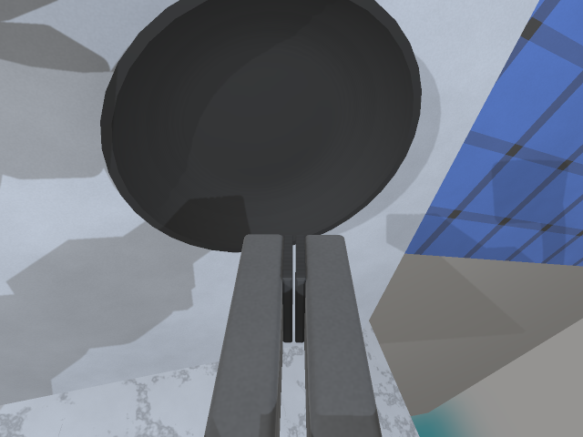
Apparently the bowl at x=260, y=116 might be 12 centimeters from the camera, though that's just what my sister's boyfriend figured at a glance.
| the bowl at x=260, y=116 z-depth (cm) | 14 |
